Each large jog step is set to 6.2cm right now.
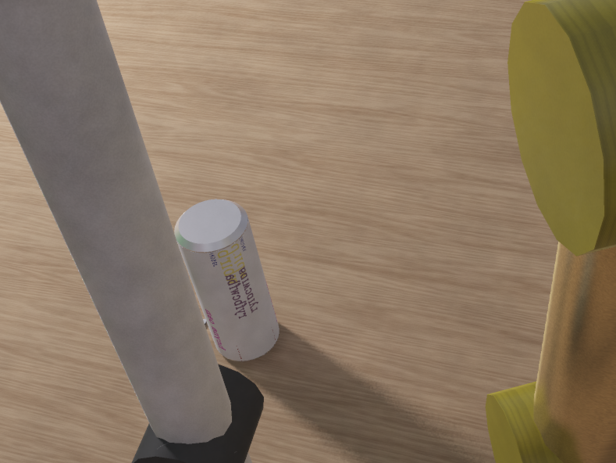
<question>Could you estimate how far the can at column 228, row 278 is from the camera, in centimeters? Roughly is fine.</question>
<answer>around 65cm</answer>
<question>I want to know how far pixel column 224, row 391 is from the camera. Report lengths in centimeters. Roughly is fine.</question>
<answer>around 45cm</answer>
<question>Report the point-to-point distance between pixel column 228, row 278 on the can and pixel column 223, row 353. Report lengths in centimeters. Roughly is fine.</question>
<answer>around 9cm</answer>
